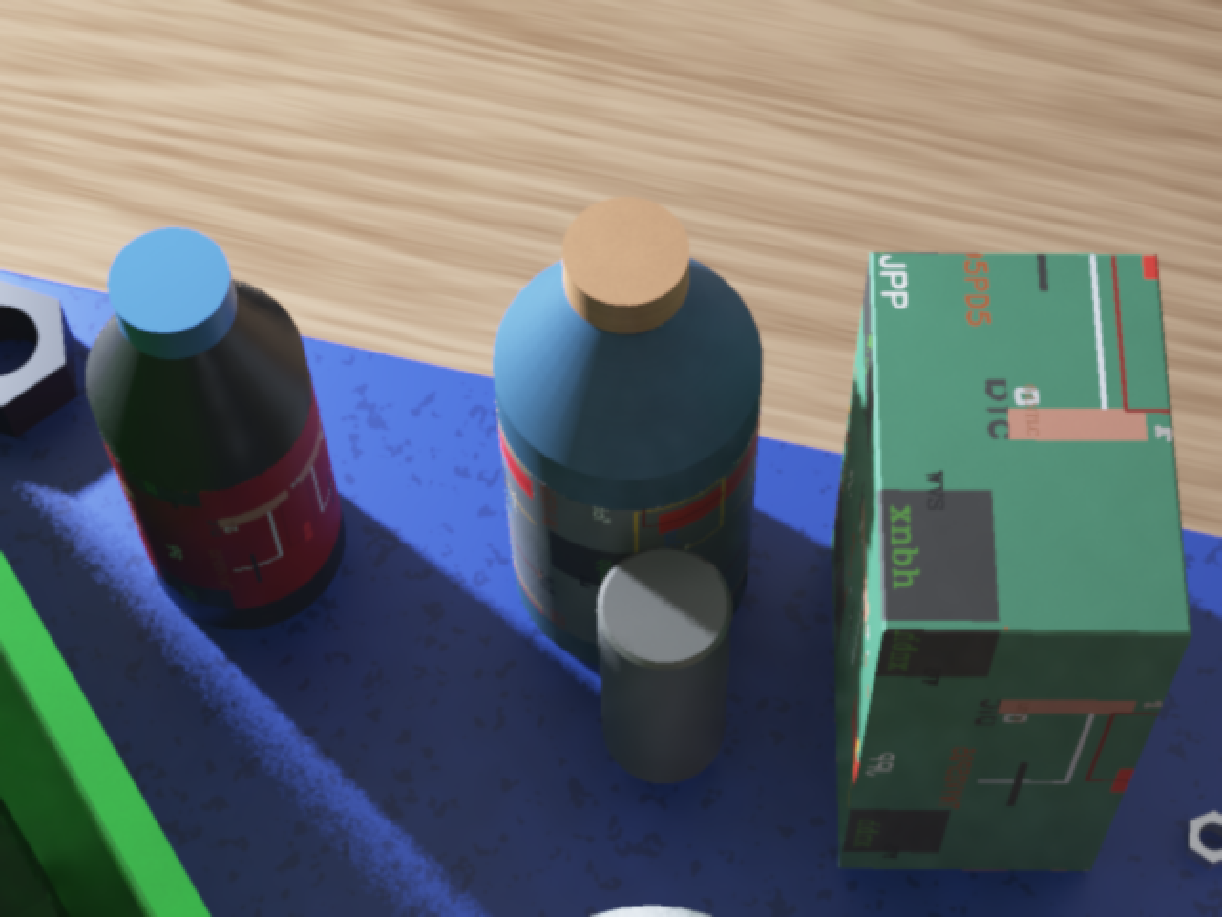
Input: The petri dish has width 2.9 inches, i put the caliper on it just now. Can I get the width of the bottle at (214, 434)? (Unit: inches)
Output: 2.2 inches.
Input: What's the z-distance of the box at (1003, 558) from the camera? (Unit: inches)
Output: 23.9 inches.
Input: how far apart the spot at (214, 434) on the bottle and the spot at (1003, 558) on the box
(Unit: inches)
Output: 8 inches.
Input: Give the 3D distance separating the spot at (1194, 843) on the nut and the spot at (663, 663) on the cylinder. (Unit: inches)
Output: 6.5 inches.
